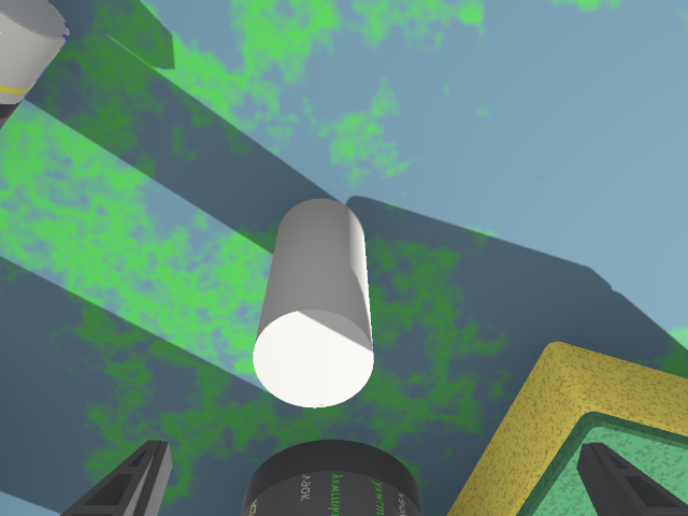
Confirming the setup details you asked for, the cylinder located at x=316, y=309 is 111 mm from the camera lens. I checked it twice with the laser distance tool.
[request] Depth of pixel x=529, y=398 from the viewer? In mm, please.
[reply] 176
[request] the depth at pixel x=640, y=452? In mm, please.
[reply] 149
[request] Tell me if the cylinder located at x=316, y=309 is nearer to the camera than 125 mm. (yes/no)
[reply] Yes.
